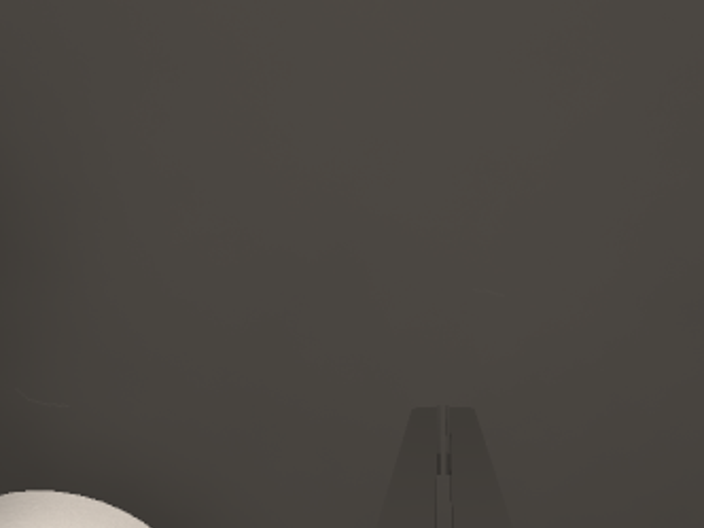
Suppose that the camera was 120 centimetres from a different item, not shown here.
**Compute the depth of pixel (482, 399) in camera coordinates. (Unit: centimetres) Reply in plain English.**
About 17.7 centimetres.

